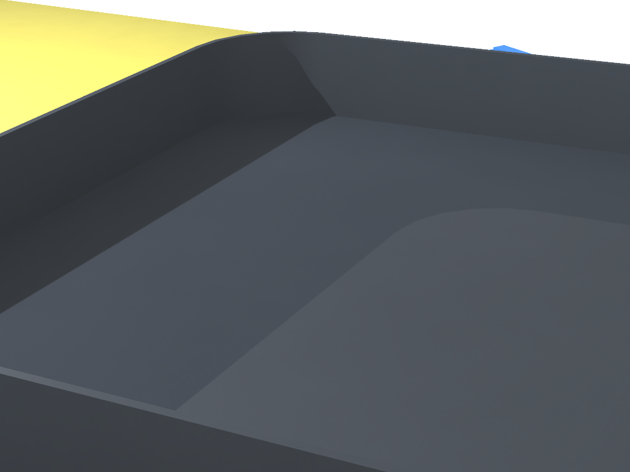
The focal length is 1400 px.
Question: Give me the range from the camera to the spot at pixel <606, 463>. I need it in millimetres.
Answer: Roughly 263 millimetres.

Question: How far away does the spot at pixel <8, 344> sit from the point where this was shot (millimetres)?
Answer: It's roughly 319 millimetres from the lens.

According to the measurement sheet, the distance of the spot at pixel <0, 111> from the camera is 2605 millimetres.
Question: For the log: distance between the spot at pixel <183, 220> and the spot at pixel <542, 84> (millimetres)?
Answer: I get 125 millimetres.

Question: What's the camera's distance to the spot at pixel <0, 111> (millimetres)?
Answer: Depth: 2605 millimetres.

